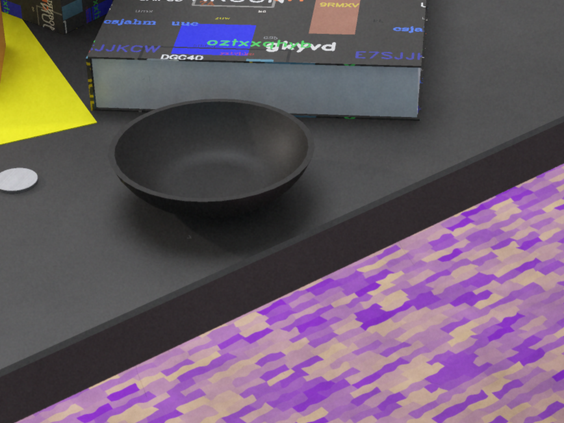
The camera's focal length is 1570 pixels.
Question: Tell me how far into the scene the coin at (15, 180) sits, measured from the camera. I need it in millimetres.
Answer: 755 mm

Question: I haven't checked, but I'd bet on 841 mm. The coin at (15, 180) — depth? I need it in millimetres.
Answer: 755 mm

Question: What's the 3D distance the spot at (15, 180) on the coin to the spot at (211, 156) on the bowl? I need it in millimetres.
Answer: 95 mm

